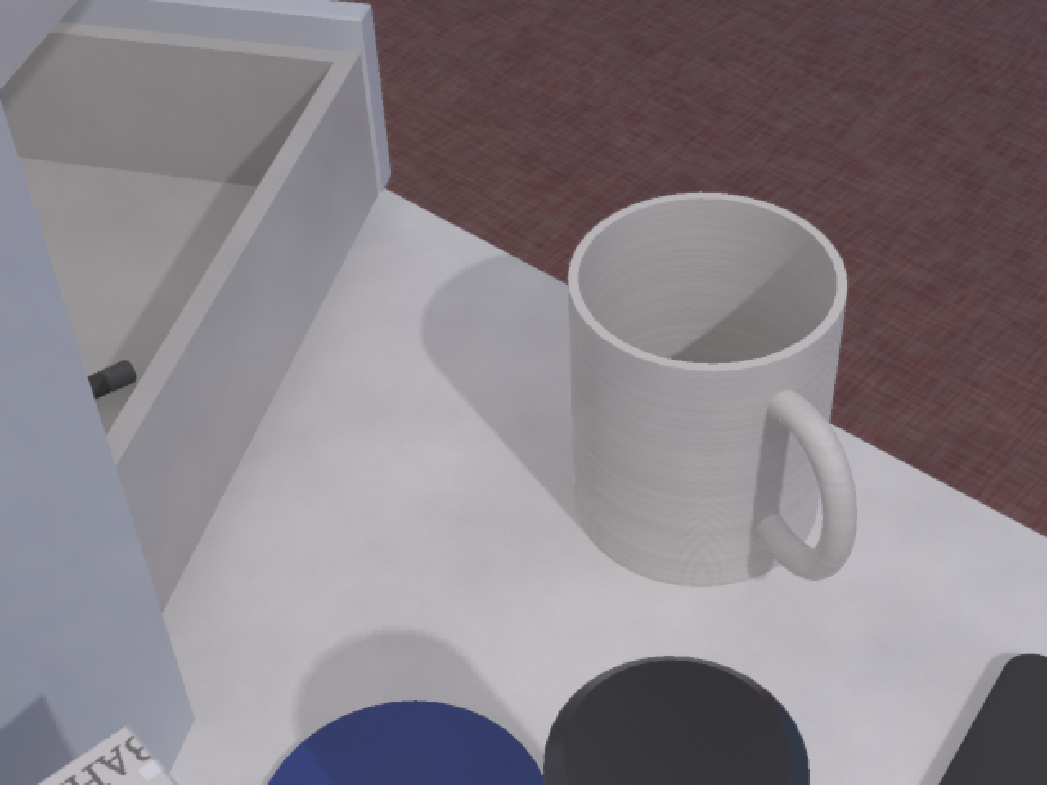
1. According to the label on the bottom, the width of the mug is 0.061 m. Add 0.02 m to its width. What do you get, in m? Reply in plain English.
That comes to 0.081 m.
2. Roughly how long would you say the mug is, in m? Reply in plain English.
Along its longest axis, the mug measures 0.096 m.
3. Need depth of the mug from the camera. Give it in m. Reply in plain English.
The camera sees the mug at a depth of 0.355 m.
